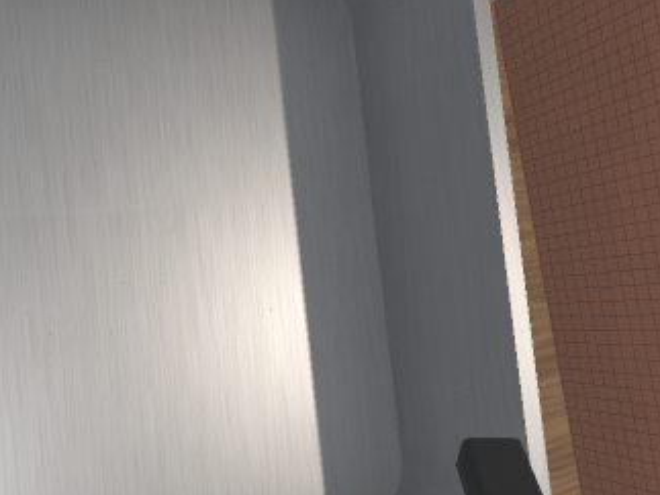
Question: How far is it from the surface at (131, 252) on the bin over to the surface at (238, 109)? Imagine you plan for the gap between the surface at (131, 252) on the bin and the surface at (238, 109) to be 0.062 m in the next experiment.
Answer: Around 0.071 m, point to point.

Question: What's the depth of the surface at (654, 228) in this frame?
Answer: Looks like 0.67 m.

